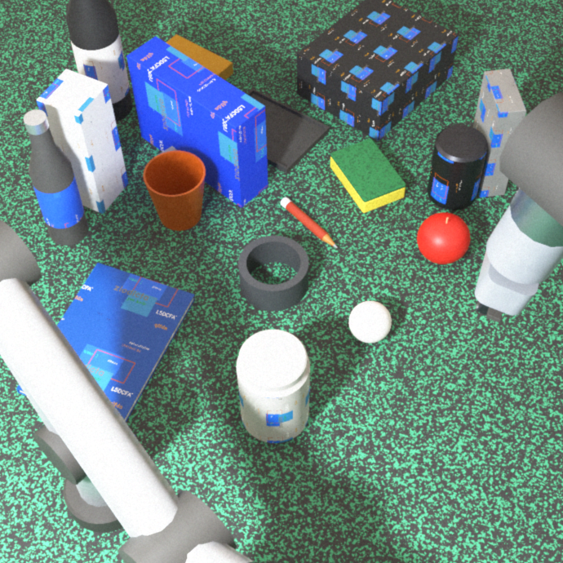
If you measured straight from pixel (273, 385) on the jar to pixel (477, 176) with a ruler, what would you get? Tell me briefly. Looks like 49.6 cm.
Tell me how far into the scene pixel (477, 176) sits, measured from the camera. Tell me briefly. Roughly 140.8 cm.
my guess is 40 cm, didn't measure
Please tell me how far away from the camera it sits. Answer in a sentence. The depth is 140.8 cm.
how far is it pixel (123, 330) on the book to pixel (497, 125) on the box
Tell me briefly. Somewhere around 59 cm.
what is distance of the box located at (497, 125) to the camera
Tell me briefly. 135 cm or so.
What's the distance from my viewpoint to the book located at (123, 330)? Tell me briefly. 131.9 cm or so.
